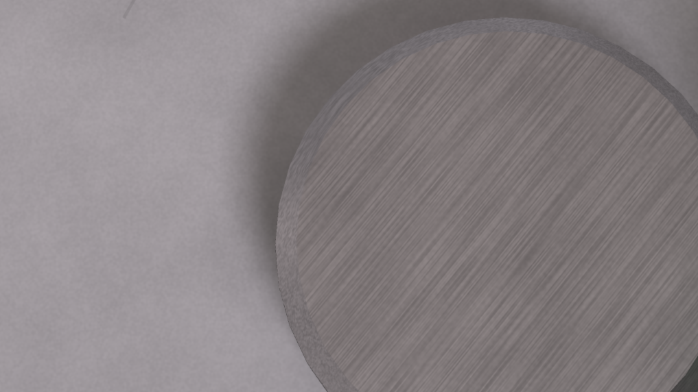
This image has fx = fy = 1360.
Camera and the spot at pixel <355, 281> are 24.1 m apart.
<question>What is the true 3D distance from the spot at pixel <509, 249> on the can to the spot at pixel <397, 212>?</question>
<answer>2.1 cm</answer>
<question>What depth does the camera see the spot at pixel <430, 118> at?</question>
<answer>24.6 cm</answer>
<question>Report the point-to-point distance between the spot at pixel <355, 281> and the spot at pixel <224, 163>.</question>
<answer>5.3 cm</answer>
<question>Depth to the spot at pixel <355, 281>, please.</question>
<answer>About 24.1 cm, going by the photo. Is 24.1 m a typo?</answer>
